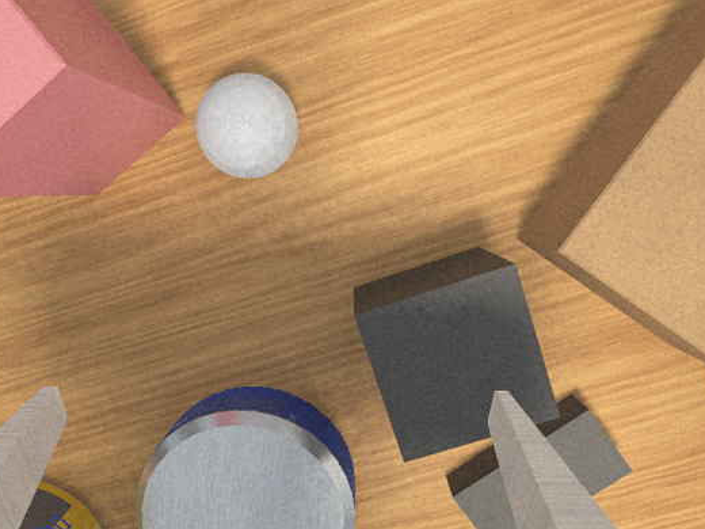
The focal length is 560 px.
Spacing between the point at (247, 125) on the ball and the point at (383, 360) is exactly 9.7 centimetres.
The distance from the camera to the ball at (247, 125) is 20.1 centimetres.
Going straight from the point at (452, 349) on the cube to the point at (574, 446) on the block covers 8.9 centimetres.
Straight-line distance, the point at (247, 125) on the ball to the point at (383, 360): 9.7 centimetres.
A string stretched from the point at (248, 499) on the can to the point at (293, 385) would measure 5.4 centimetres.
